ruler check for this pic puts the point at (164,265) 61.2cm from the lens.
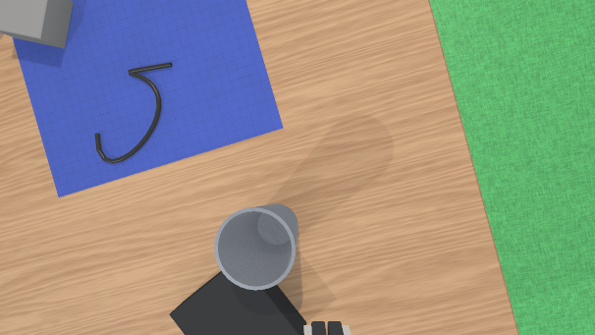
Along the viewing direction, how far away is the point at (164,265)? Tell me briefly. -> It's 61.2cm.
